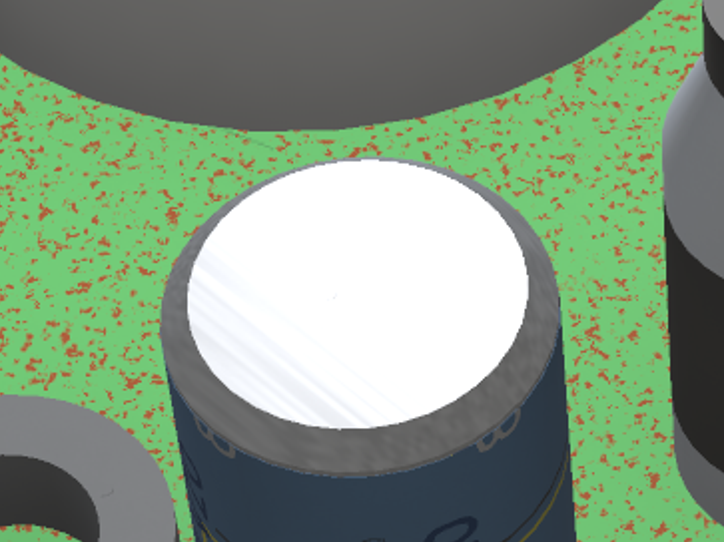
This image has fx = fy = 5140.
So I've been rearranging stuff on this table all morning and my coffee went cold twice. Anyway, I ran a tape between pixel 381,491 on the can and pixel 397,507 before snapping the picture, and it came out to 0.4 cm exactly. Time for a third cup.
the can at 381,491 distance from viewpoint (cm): 59.7
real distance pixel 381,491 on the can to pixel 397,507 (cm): 0.4
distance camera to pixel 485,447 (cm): 59.9
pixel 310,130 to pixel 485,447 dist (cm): 18.6
